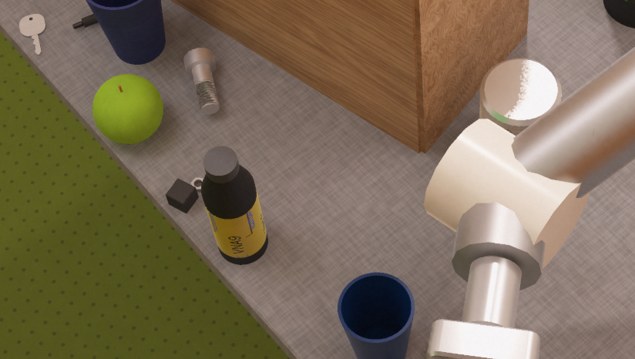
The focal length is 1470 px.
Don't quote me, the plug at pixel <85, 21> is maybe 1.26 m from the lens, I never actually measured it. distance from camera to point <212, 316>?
2.4 m.
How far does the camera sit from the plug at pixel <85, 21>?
1.54 m.
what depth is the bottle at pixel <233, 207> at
1.3 m.
